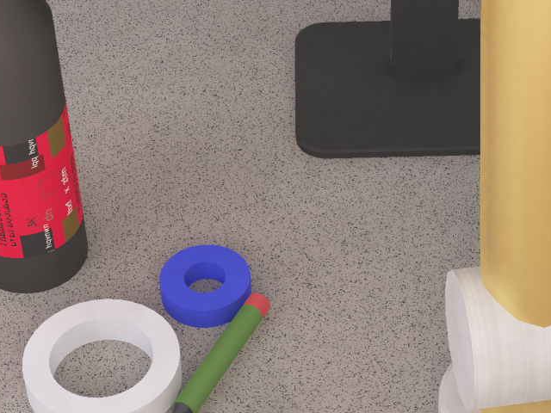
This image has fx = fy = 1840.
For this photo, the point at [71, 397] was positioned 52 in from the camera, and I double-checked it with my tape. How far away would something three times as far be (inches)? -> 156
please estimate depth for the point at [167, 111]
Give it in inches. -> 62
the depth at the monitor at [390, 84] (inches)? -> 62
